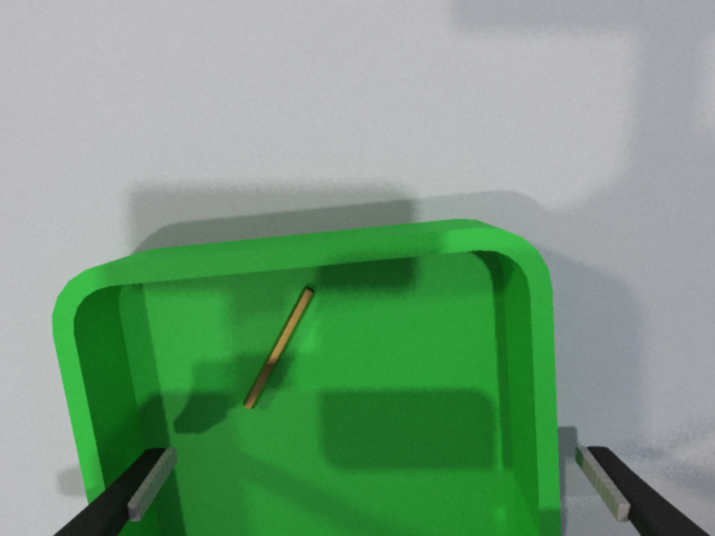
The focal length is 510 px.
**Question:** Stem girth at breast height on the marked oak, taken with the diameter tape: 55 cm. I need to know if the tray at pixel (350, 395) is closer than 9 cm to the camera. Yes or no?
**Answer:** no

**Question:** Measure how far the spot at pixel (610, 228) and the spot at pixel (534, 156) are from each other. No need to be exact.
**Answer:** ~3 cm

